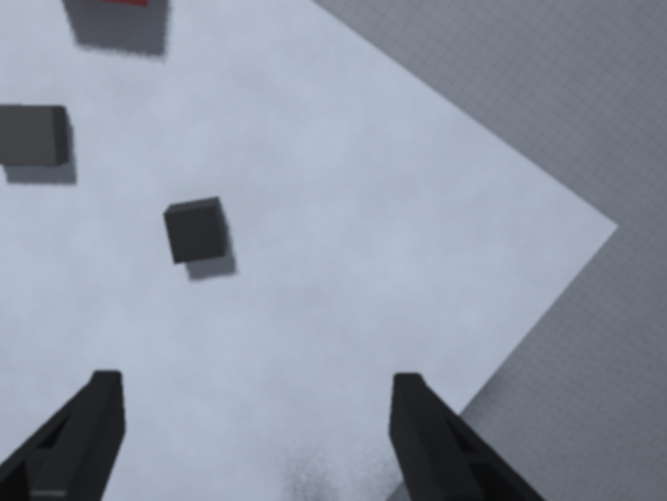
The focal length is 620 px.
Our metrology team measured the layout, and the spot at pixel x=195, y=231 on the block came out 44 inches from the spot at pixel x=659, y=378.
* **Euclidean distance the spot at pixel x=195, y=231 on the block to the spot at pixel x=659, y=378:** 44 inches
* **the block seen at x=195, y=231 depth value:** 12.3 inches
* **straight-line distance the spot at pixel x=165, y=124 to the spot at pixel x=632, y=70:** 36.5 inches
